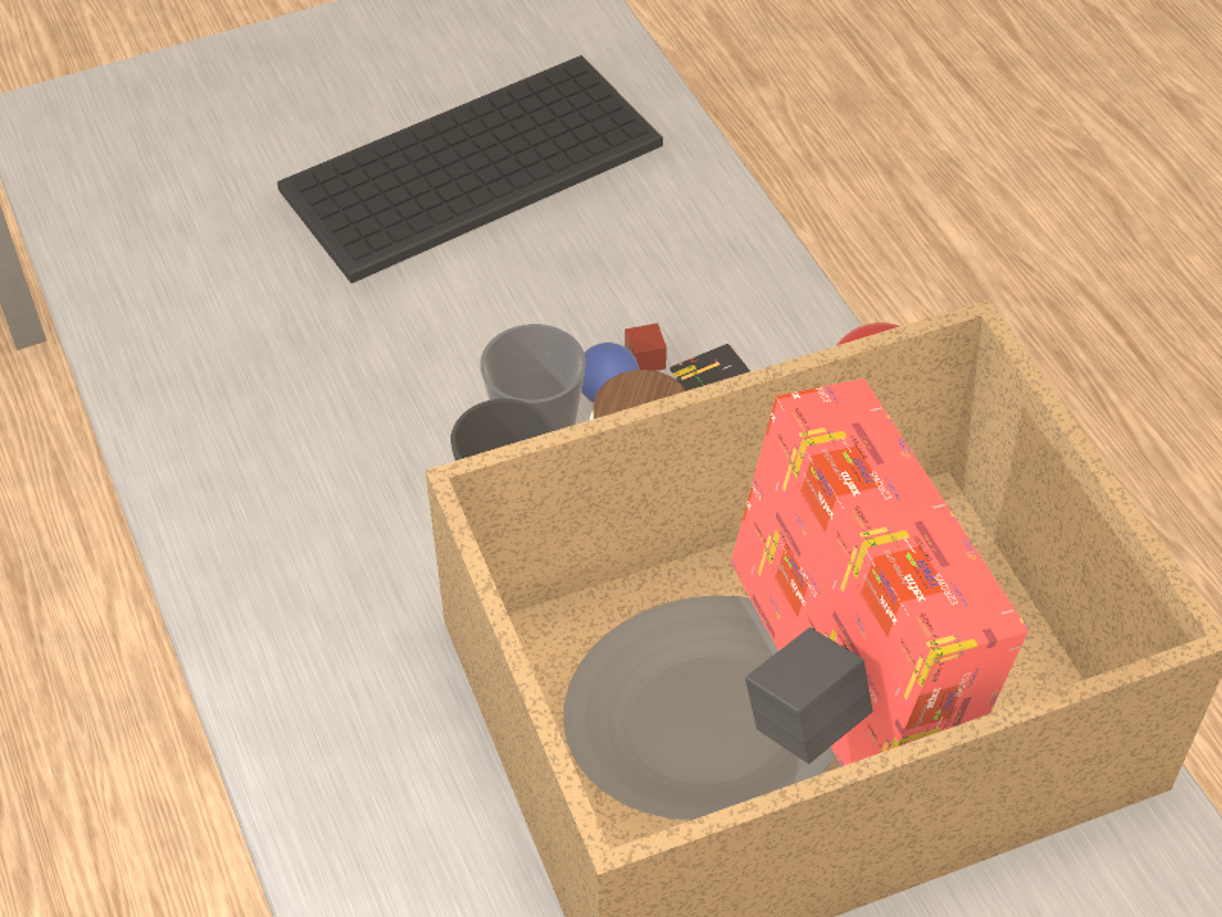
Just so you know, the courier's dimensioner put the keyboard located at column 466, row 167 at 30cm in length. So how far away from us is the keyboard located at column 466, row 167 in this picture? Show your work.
Physical size = 30.0 cm, as given
Endpoints: (312, 233), (623, 96)
Apparent size = sqrt((623 - 312)^2 + (233 - 96)^2) = 340 px
Focal length: about 1930 px
Distance = focal length * physical size / apparent size = 1930 * 30.0 / 340 = 170.3 cm
